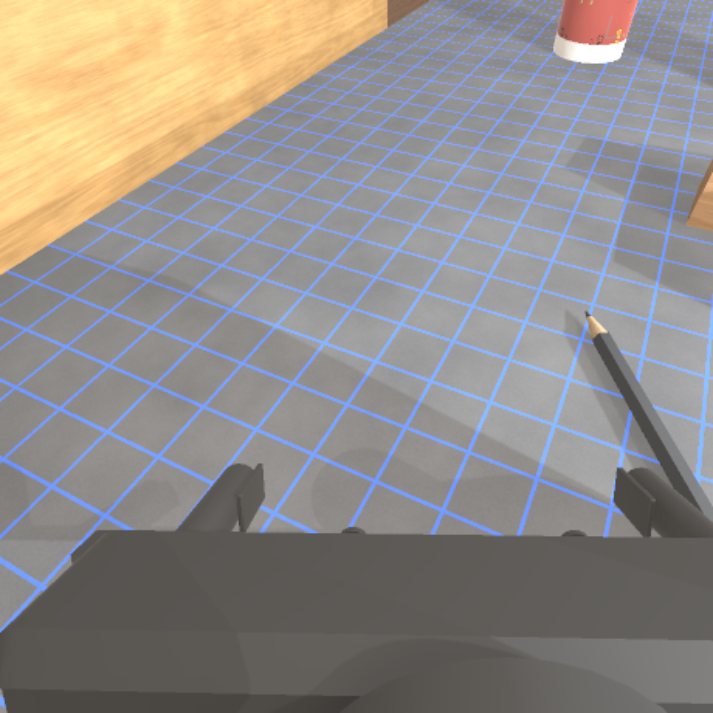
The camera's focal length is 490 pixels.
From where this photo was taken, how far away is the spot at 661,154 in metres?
0.346
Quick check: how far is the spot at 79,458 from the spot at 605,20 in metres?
0.539
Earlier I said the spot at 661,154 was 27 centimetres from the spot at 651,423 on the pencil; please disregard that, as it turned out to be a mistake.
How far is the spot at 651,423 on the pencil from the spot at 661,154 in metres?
0.257
